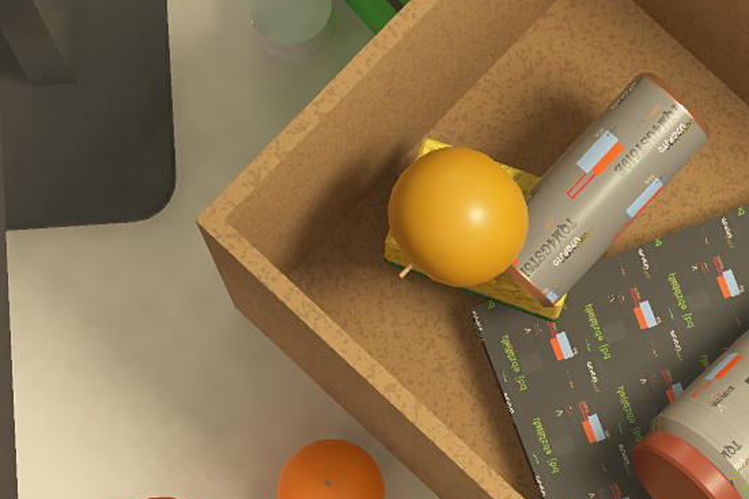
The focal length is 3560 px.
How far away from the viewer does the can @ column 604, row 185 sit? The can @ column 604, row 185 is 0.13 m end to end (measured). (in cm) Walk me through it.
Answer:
True size ≈ 13.0 cm (from the question)
Edge pixels: (512, 279), (682, 97)
Size in the image = √((682 − 512)² + (279 − 97)²) = 249 px
Distance = focal length × true size ÷ size in the image = 3560 × 13.0 ÷ 249 = 185.9 cm
